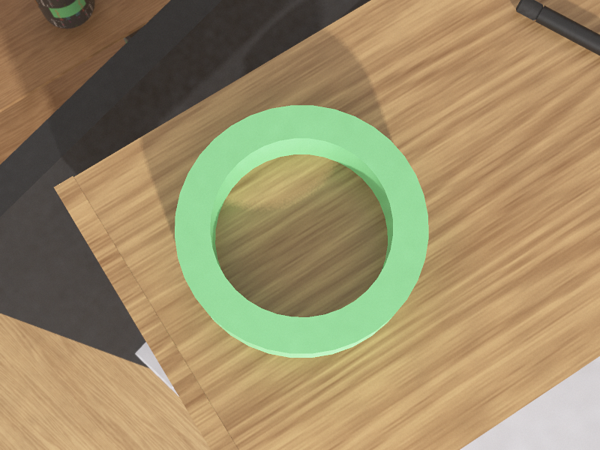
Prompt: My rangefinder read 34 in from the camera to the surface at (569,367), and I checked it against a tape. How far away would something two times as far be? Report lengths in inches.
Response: It works out to 68 in.

